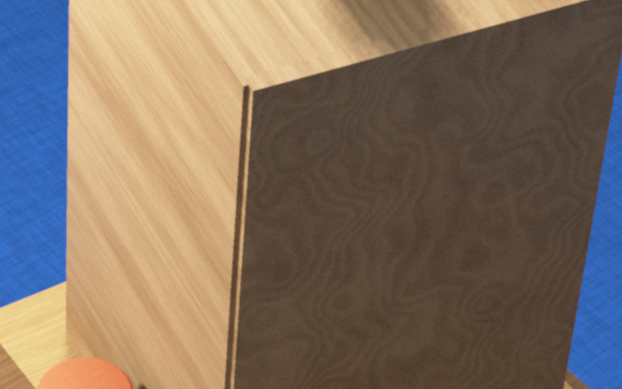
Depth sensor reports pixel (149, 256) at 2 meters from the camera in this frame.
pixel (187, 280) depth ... 1.9 meters
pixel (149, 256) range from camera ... 2 meters
